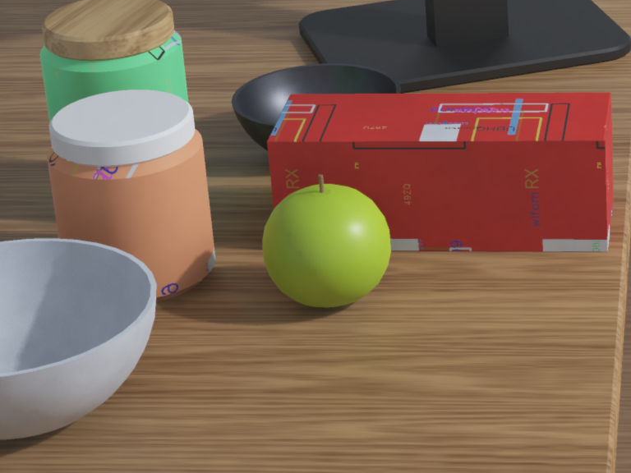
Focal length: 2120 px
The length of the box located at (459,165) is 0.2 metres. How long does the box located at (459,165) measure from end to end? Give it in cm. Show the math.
True size ≈ 20.0 cm (given)
So the length is 20.0 cm.
